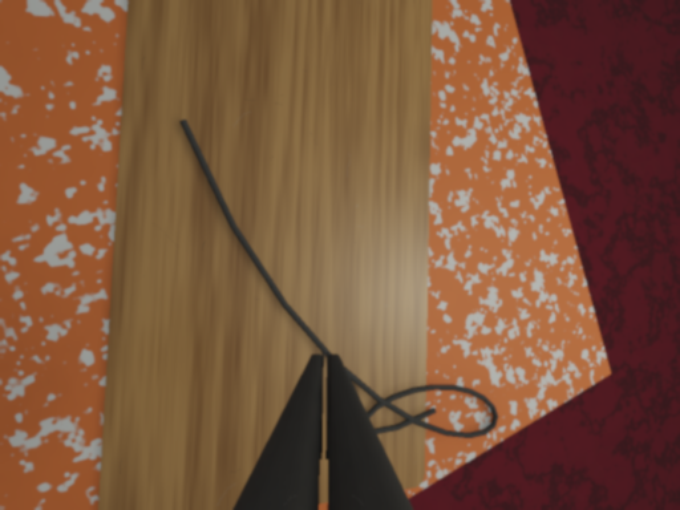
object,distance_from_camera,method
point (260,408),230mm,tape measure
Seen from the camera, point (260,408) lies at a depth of 230mm.
